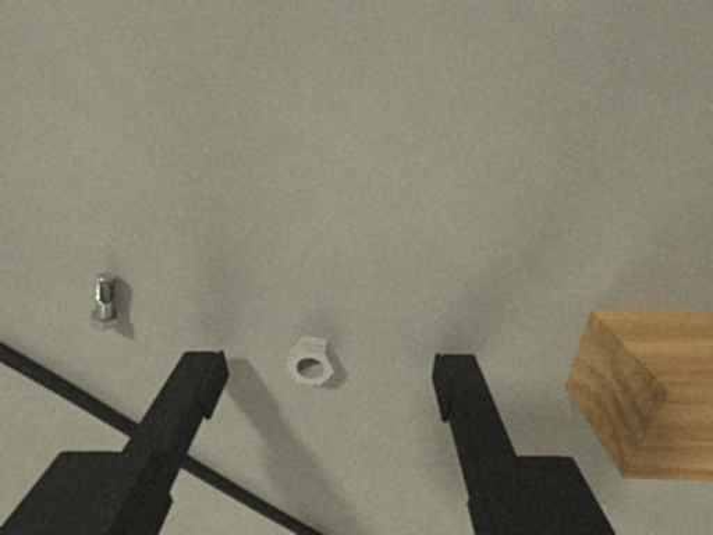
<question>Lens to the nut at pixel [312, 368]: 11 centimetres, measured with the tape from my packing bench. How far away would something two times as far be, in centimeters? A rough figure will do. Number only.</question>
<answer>22</answer>
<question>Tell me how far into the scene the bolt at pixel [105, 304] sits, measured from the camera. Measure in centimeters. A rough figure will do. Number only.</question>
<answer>10</answer>
